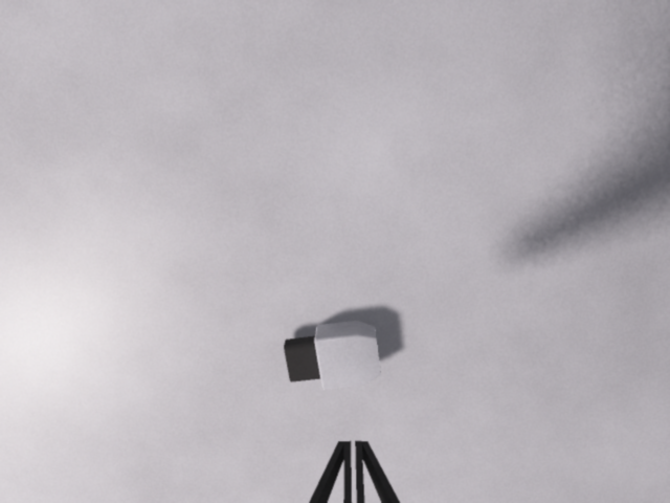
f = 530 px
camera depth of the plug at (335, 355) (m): 0.17
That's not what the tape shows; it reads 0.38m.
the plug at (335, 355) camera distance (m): 0.38
